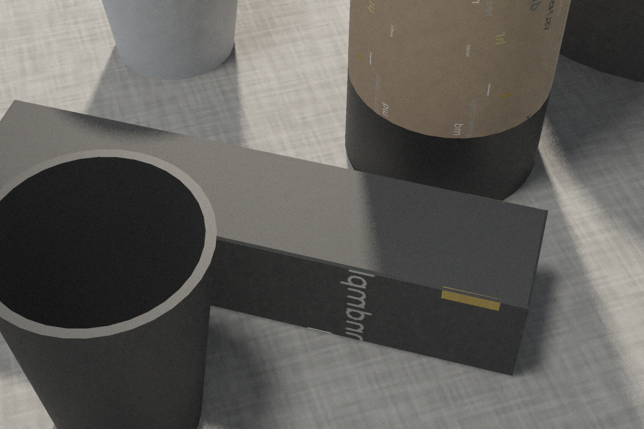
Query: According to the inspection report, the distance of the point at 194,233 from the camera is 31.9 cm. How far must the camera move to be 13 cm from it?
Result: 18.9 cm.
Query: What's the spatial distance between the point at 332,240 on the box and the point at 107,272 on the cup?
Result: Approximately 7.2 cm.
